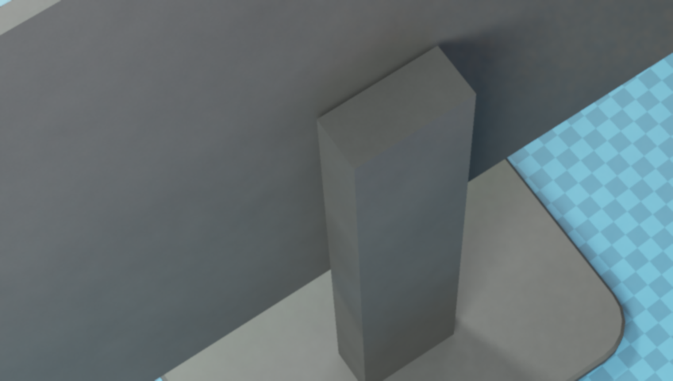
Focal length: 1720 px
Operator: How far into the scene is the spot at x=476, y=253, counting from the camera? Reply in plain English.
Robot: The z-distance from the camera to the spot at x=476, y=253 is 90.9 cm.
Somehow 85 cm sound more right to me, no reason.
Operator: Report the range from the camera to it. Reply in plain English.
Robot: The depth of the spot at x=476, y=253 is 90.9 cm.
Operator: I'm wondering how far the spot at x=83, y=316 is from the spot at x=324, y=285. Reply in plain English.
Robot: A straight line from the spot at x=324, y=285 to the spot at x=83, y=316 would be 25.6 cm long.
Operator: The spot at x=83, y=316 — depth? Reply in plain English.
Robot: The distance from the camera to the spot at x=83, y=316 is 66.5 cm.
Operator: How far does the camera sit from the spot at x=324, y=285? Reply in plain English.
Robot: The depth of the spot at x=324, y=285 is 90.4 cm.
